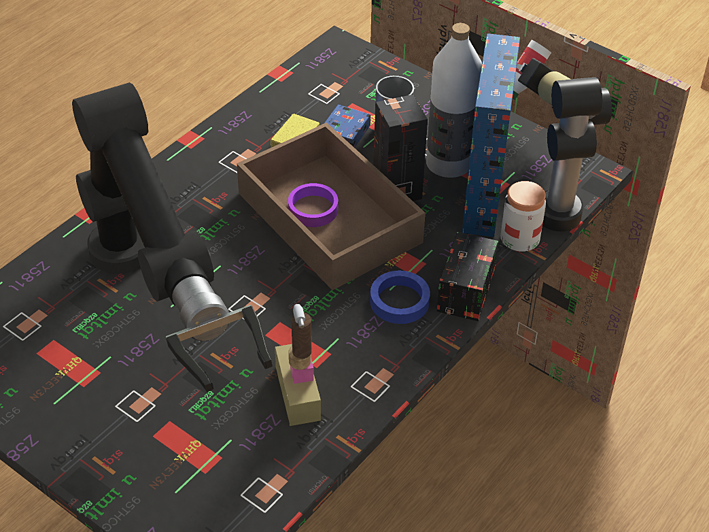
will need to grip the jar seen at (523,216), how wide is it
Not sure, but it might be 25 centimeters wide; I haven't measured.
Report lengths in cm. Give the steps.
Distance from the camera ≈ 224.4 cm
Endpoints: (503, 213), (542, 219)
Span in the image = √((542 − 503)² + (219 − 213)²) = 39 px
Focal length ≈ 1290 px
True span = distance from the camera × span in the image ÷ focal length = 224.4 × 39 ÷ 1290 = 6.8 cm
